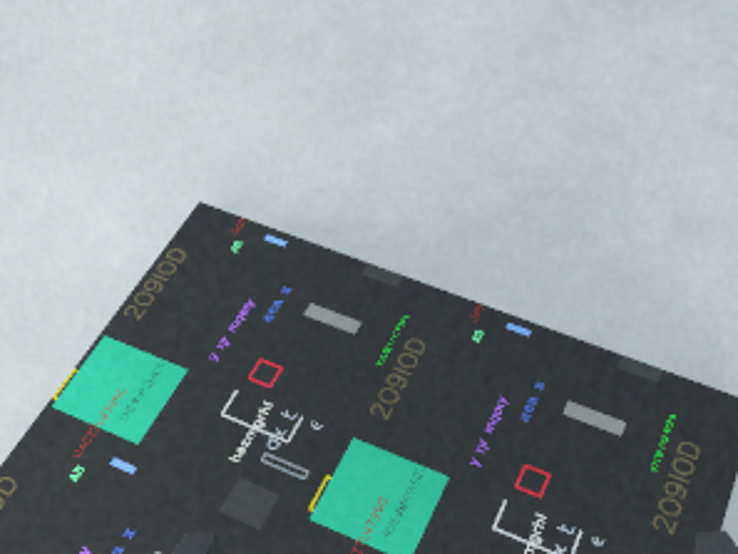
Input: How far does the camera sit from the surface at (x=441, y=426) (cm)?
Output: 23.8 centimeters.
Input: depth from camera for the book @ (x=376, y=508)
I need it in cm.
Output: 22.8 centimeters.
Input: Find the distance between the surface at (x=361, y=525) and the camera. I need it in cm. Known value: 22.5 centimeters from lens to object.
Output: 22.5 centimeters.
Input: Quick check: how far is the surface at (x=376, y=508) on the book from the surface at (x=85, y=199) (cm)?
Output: 15.7 centimeters.
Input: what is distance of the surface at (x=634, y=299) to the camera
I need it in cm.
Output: 27.9 centimeters.
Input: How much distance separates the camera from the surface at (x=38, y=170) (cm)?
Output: 33 centimeters.
